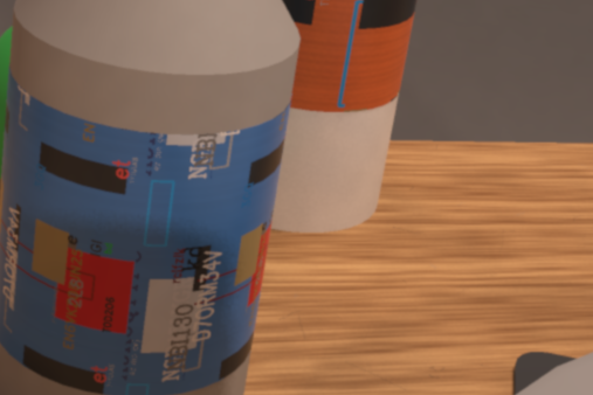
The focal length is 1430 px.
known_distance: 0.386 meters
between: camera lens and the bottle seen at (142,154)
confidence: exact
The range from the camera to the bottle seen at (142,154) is 0.386 meters.
